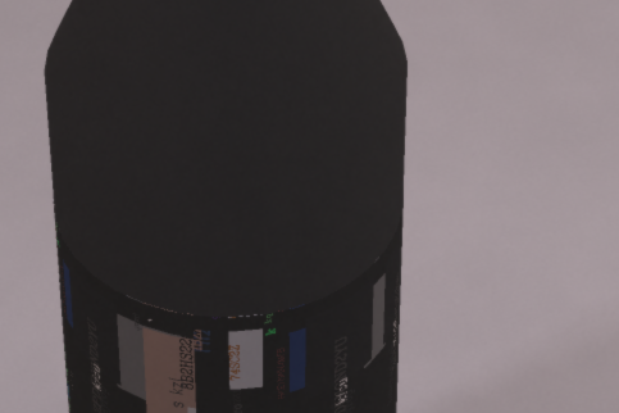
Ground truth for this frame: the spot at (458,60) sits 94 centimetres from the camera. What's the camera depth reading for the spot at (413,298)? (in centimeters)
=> 86.4 centimeters
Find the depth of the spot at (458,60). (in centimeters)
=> 94 centimeters
